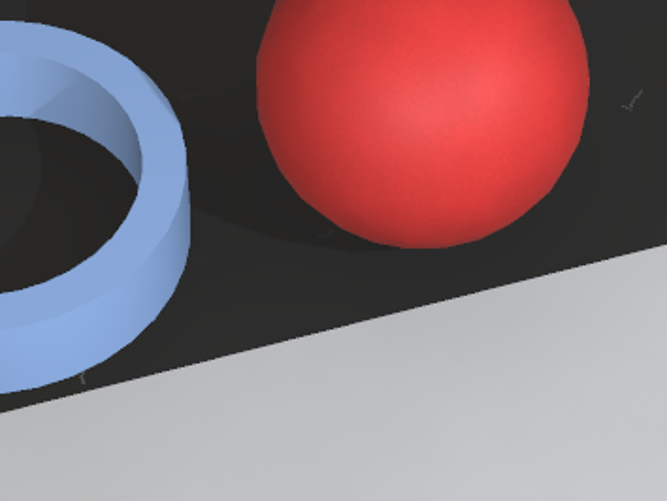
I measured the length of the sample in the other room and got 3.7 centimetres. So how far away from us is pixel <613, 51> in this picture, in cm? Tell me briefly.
Looks like 74.6 cm.
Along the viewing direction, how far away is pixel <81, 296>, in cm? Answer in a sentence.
I'd estimate 66.8 cm.
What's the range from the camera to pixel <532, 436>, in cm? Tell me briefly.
67.2 cm.
